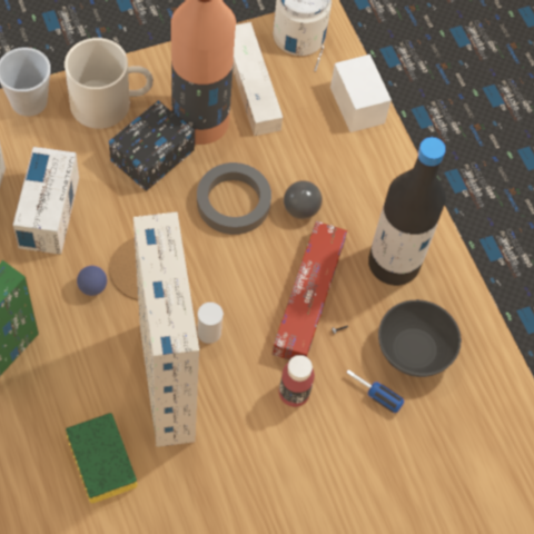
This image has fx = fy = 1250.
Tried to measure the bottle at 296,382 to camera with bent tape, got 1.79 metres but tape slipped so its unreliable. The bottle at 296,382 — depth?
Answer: 1.63 metres
